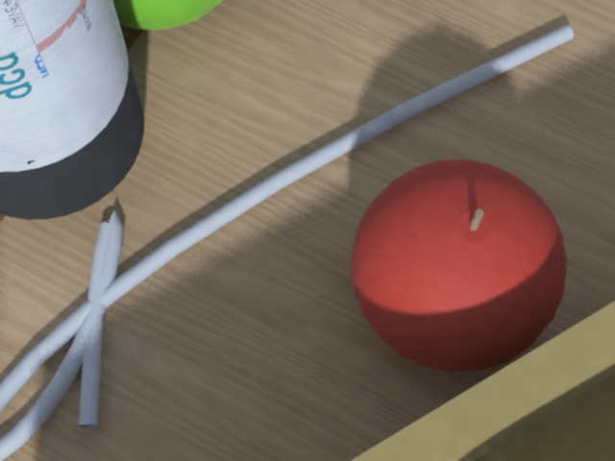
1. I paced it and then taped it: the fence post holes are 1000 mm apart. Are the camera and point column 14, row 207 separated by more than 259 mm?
Yep.
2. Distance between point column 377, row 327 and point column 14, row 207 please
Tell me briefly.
Straight-line distance, point column 377, row 327 to point column 14, row 207: 139 mm.
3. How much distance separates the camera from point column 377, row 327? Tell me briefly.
Point column 377, row 327 has a depth from the camera of 311 mm.
